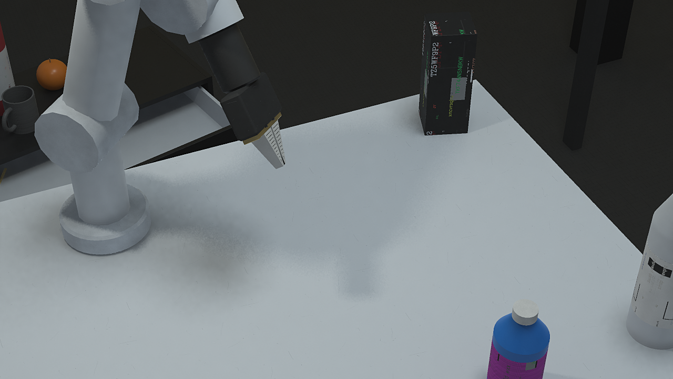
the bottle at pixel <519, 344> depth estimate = 1.23 m
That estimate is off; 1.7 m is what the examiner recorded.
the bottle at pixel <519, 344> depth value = 1.7 m
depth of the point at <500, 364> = 1.74 m
